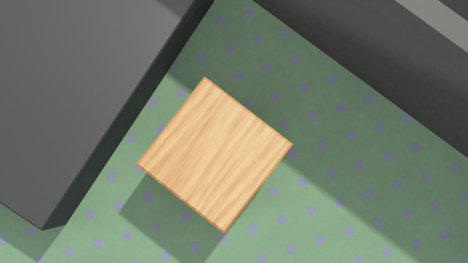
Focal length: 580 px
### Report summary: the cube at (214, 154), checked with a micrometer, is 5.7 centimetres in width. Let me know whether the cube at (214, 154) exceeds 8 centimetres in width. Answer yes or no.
No.

